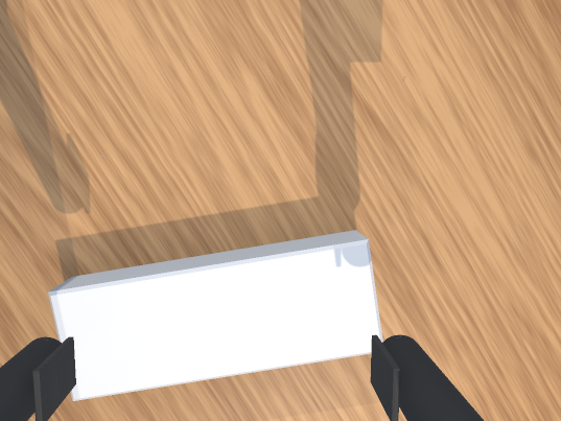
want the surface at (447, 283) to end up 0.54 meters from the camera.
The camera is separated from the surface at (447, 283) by 0.2 meters.
